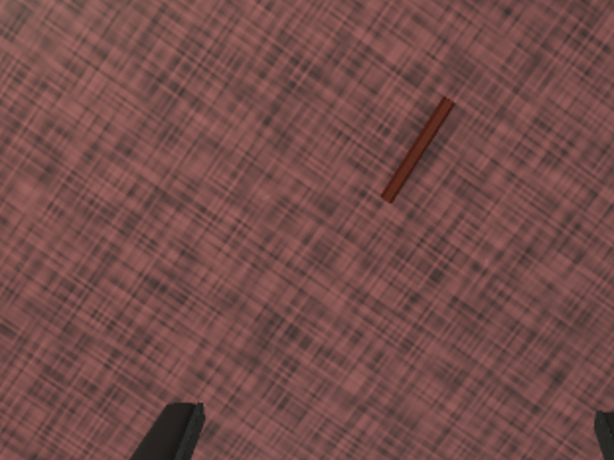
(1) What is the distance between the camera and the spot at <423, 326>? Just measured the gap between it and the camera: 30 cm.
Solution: 30 cm.
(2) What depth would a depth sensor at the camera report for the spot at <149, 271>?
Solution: About 30.8 cm.
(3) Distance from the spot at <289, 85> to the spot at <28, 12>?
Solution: About 10.8 cm.
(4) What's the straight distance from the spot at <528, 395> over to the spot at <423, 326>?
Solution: About 5.3 cm.
